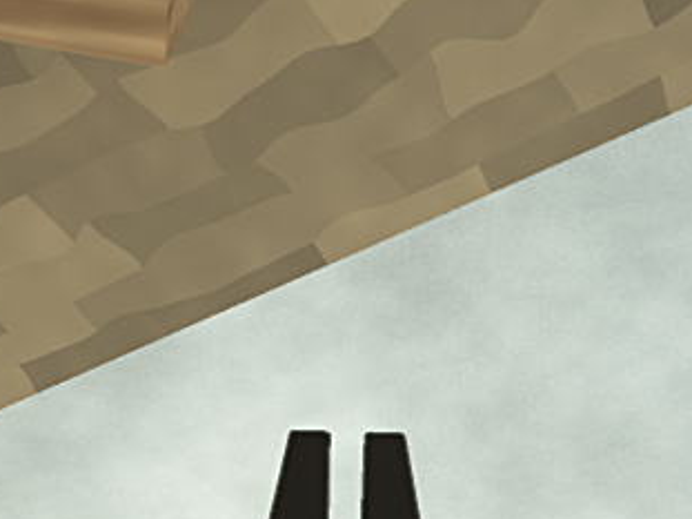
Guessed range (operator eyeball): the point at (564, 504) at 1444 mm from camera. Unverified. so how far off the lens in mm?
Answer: 286
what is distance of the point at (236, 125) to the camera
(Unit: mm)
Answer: 204
